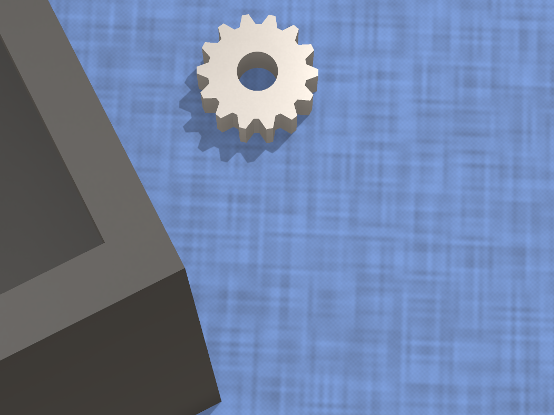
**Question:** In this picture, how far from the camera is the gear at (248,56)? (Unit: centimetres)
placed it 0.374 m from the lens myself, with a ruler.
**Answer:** 37.4 centimeters.

